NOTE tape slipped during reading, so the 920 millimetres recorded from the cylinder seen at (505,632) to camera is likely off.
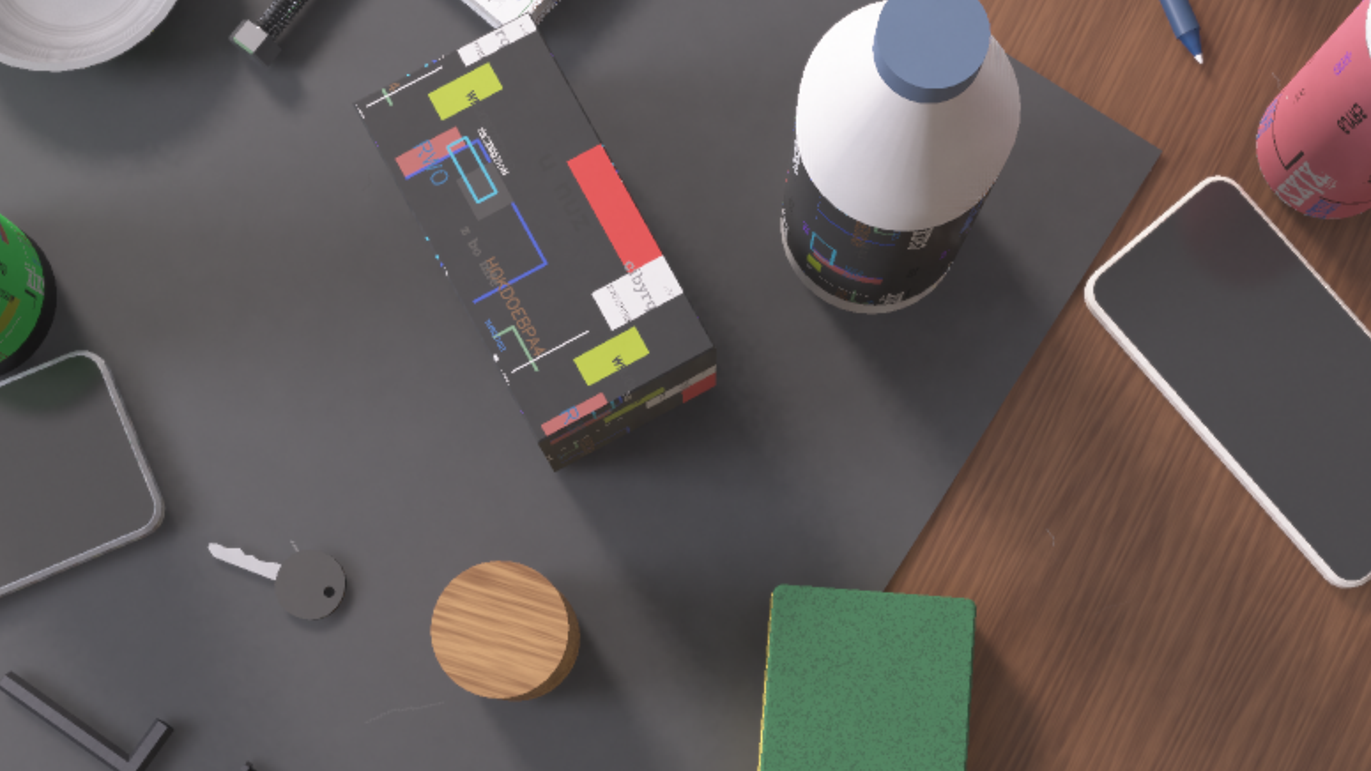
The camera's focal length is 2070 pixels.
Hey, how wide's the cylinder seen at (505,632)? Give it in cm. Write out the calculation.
Depth: about 66.8 cm
Edges: (432, 630), (579, 630)
Size in pixels = 579 - 432 = 147 px
Physical size = depth * size in pixels / focal length = 66.8 * 147 / 2070 = 4.7 cm
